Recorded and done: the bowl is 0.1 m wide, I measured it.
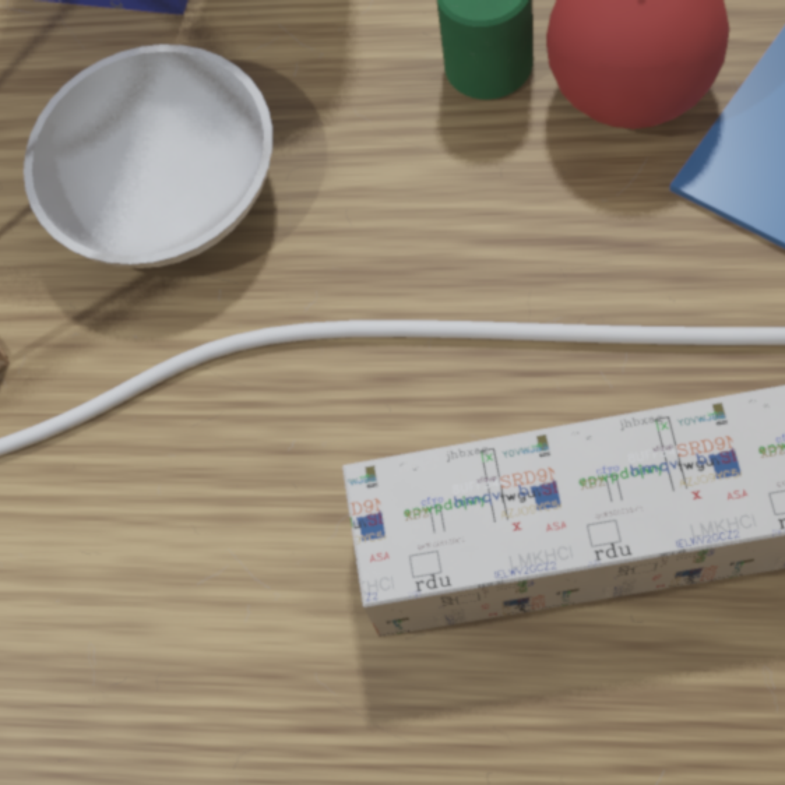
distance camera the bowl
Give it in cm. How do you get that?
Physical size = 10.0 cm (as stated)
Opposite edges: (25, 156), (270, 156)
Apparent size = 270 - 25 = 245 px
Focal length ≈ 1340 px
Distance from the camera = focal length * physical size / apparent size = 1340 * 10.0 / 245 = 54.7 cm
